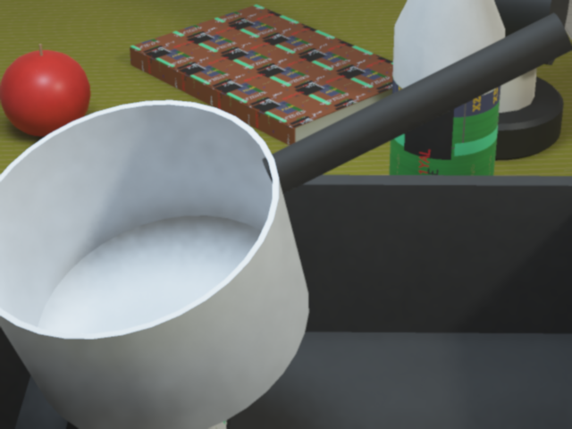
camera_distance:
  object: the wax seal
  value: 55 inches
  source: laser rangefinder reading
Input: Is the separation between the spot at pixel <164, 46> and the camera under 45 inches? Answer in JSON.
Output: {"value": false}
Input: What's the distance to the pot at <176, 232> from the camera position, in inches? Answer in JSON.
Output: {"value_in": 33}
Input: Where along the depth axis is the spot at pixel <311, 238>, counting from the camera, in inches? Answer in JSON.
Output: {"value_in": 36}
